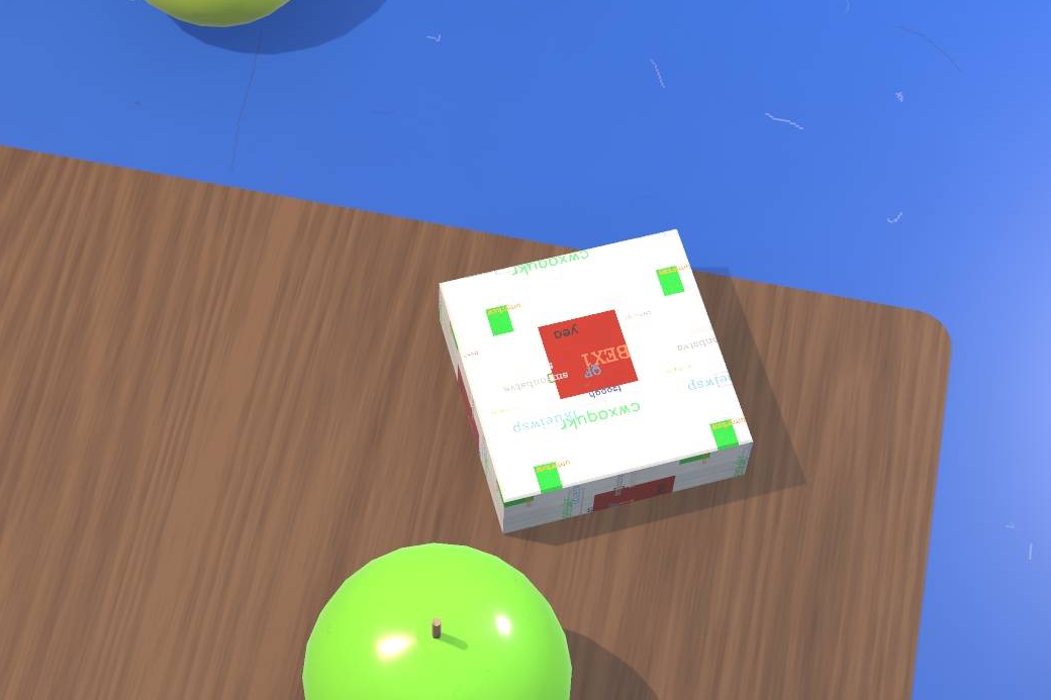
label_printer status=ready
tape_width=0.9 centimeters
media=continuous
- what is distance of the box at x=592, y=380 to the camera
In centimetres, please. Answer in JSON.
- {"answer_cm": 72.8}
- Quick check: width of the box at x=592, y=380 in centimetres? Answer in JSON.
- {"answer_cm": 8.3}
